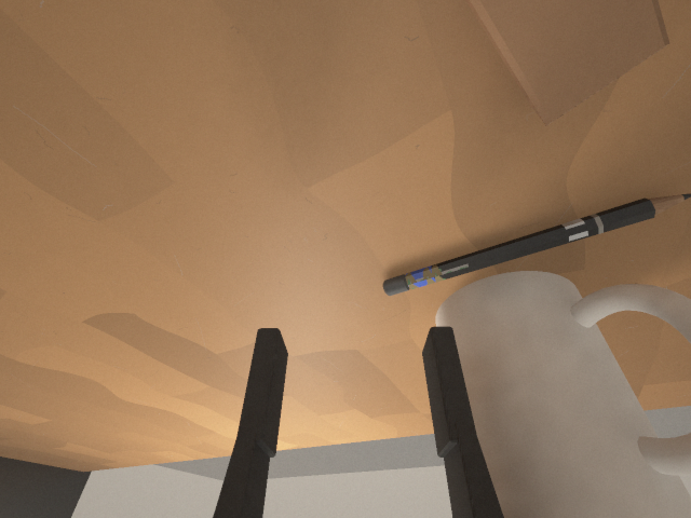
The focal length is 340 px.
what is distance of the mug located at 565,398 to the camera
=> 116 mm.
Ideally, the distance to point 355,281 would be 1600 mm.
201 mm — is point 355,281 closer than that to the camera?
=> Yep.
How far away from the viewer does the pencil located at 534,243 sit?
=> 131 mm.
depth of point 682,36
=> 84 mm.
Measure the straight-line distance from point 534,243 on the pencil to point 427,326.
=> 79 mm.
